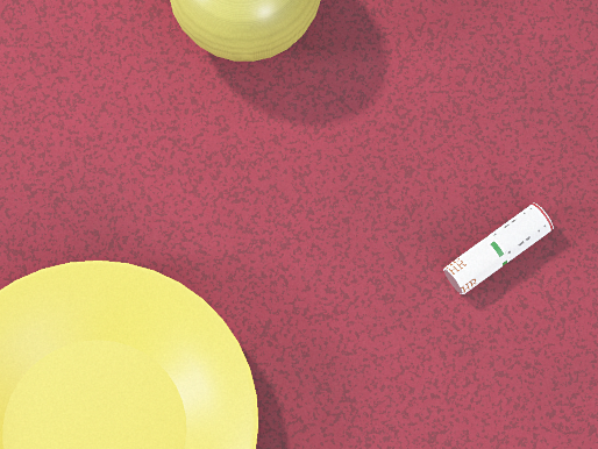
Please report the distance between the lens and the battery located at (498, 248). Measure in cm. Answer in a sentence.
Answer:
The z-distance from the camera to the battery located at (498, 248) is 96.2 centimeters.
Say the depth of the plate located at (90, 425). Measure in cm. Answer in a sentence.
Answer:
The distance between the lens and the plate located at (90, 425) is 95.3 centimeters.
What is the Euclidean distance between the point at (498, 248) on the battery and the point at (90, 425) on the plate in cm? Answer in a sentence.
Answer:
The vector from the point at (498, 248) on the battery to the point at (90, 425) on the plate has a length of 19.2 centimeters.
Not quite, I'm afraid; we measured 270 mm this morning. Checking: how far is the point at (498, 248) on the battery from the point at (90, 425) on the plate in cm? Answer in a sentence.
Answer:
The direct distance between the point at (498, 248) on the battery and the point at (90, 425) on the plate works out to 27 centimeters.
